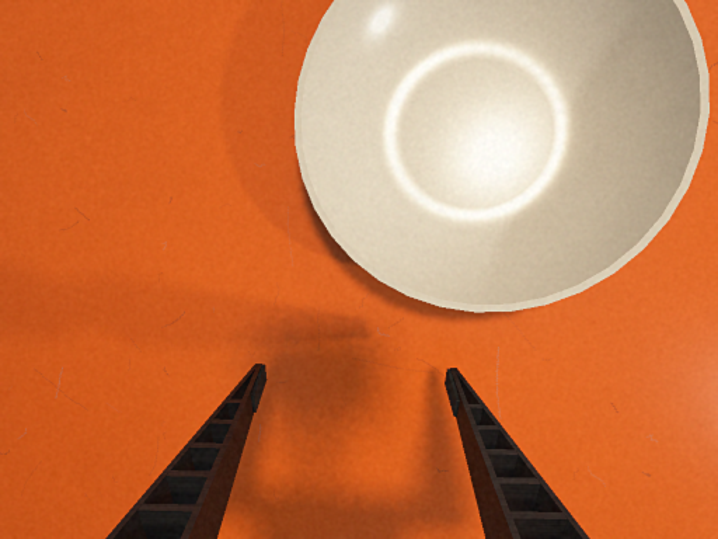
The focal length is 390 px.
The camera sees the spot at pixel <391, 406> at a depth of 0.195 meters.
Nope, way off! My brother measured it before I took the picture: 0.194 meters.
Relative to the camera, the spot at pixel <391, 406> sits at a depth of 0.194 meters.
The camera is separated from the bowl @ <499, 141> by 0.178 meters.
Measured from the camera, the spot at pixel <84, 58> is 0.21 meters away.
